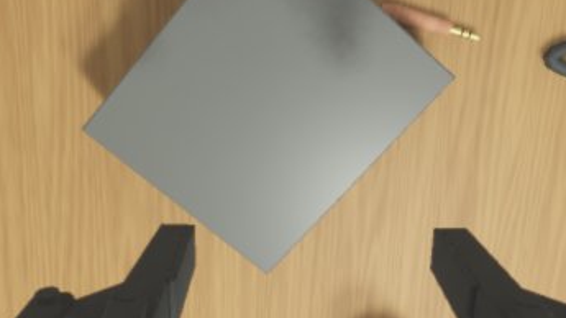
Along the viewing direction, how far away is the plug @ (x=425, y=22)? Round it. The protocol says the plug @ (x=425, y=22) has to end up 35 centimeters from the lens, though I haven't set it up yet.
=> About 25 centimeters.
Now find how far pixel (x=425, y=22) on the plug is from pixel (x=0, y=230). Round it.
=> About 22 centimeters.
